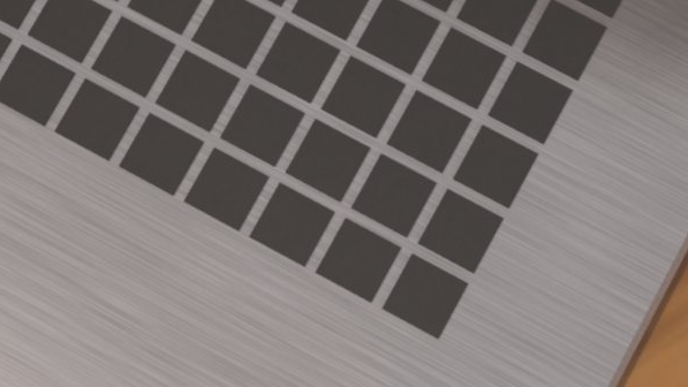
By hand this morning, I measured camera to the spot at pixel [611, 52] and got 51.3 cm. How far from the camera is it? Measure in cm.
51.3 cm.
